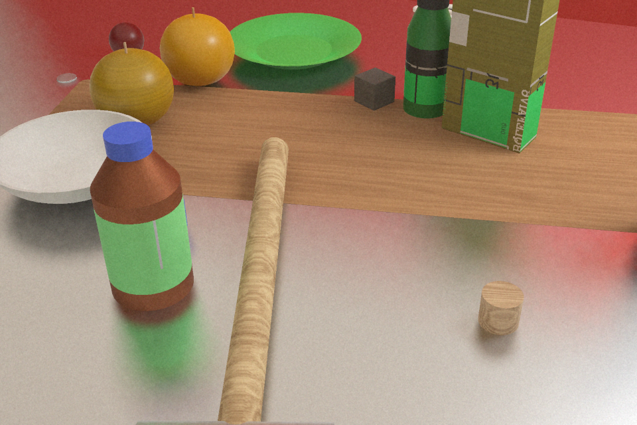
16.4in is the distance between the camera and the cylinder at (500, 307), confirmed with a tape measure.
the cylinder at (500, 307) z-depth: 16.4in
